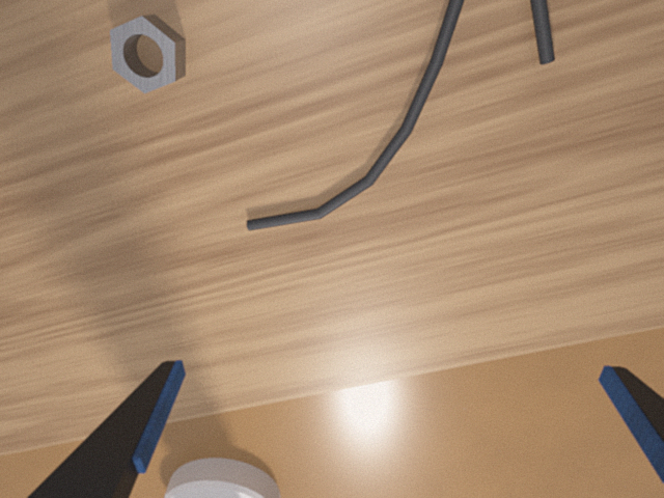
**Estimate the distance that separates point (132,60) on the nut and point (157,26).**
approximately 20 millimetres

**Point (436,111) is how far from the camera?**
approximately 199 millimetres

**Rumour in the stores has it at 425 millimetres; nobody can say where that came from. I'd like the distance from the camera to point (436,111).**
approximately 199 millimetres

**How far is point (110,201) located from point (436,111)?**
approximately 168 millimetres

